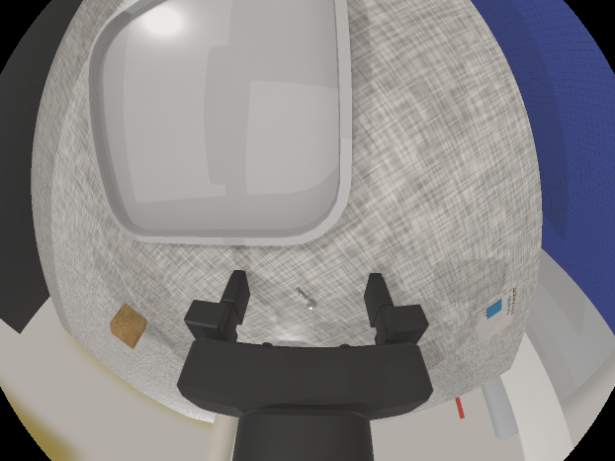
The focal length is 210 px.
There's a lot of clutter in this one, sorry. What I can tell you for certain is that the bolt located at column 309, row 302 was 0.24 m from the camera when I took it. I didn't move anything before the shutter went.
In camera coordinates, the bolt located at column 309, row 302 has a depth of 0.24 m.
